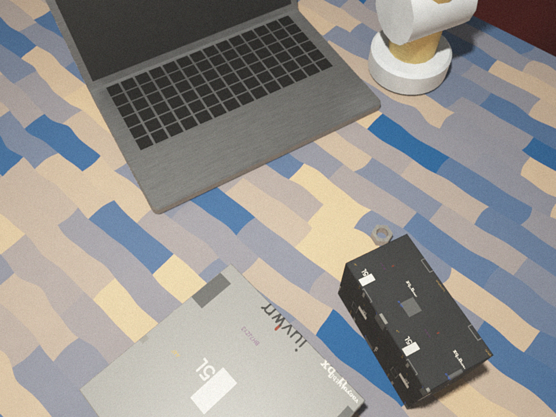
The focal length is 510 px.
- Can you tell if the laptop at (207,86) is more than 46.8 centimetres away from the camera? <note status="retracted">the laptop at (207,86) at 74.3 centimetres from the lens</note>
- Yes.
